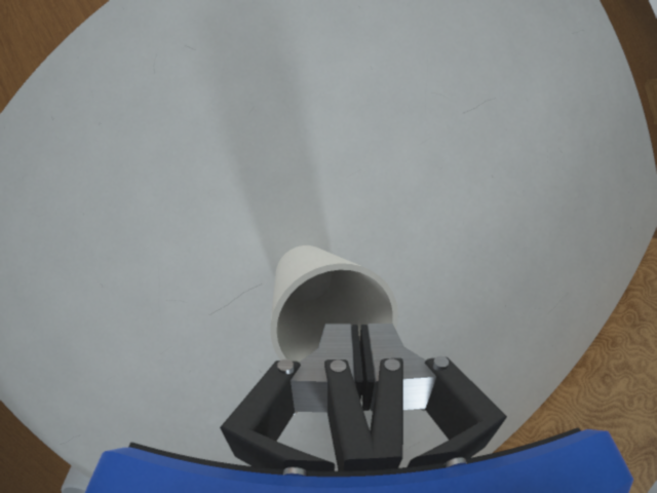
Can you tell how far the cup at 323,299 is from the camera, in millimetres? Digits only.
233
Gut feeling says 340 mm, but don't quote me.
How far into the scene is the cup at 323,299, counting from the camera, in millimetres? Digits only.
233
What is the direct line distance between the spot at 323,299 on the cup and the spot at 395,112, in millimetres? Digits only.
157
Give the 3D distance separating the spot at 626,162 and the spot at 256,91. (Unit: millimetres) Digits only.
554
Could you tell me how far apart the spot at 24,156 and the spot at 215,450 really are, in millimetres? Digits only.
321
